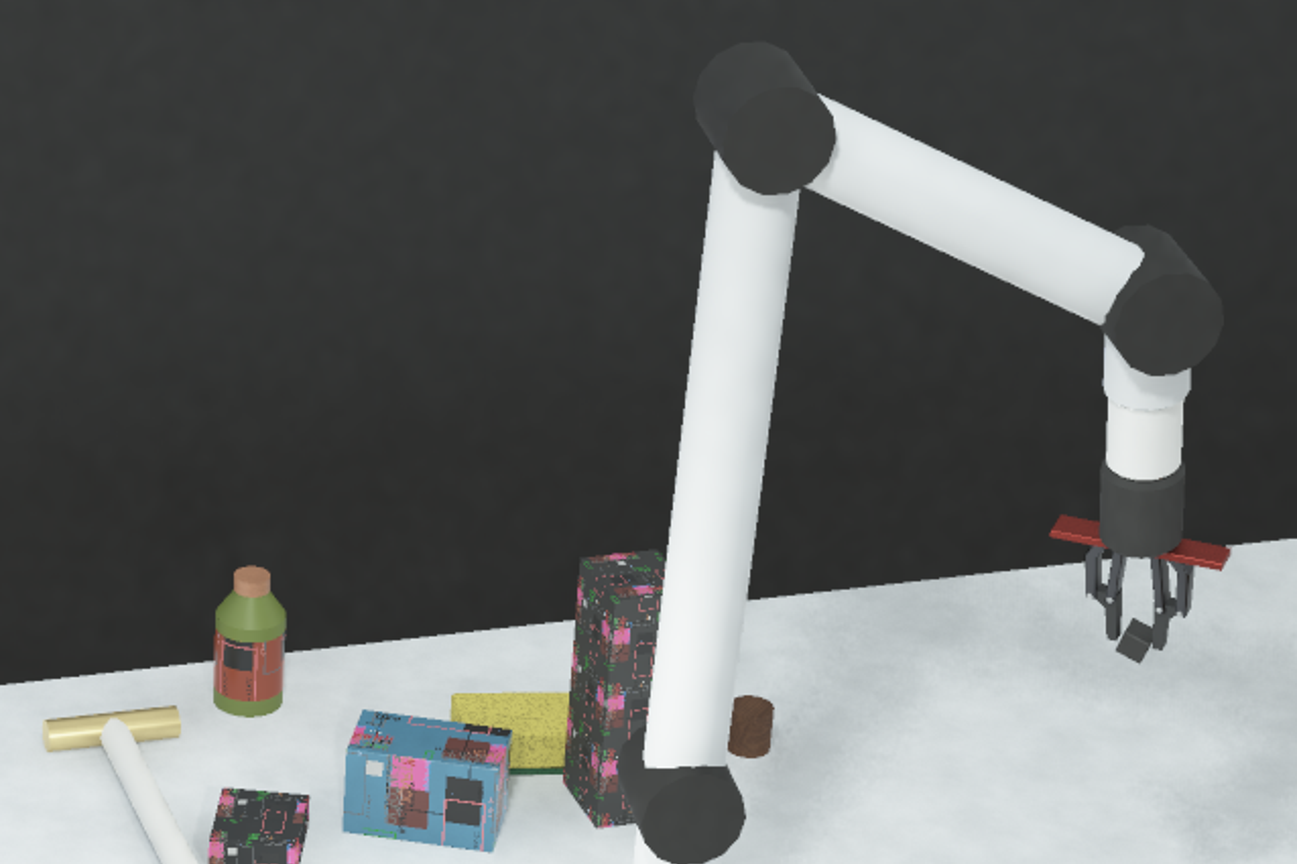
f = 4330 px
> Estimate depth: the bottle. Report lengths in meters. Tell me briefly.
3.56 metres from the camera.
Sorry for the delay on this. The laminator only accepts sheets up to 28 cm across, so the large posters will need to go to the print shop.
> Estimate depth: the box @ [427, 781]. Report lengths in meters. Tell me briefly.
About 3.4 metres.
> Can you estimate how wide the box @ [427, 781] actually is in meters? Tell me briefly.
Maybe 0.13 metres.
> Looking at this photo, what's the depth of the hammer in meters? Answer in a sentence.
The camera is 3.43 metres from the hammer.
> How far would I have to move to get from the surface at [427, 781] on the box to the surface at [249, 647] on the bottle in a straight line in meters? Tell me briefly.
roughly 0.24 metres
